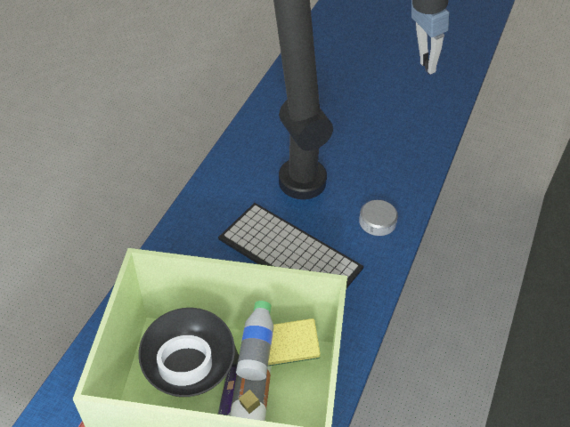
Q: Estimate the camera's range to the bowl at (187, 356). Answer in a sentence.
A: The range from the camera to the bowl at (187, 356) is 124.1 centimeters.
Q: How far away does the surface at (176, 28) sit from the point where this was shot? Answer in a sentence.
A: The distance between the lens and the surface at (176, 28) is 346.4 centimeters.
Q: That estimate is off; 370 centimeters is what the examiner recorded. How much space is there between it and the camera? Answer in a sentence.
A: The z-distance from the camera to the surface at (176, 28) is 370 centimeters.
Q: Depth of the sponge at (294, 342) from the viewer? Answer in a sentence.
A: The camera sees the sponge at (294, 342) at a depth of 132.7 centimeters.
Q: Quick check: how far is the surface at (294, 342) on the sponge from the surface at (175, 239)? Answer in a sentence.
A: A string stretched from the surface at (294, 342) on the sponge to the surface at (175, 239) would measure 49.6 centimeters.
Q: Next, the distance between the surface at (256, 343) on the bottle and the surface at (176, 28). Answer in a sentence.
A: In the real scene, the surface at (256, 343) on the bottle and the surface at (176, 28) are separated by 275.8 centimeters, point to point.
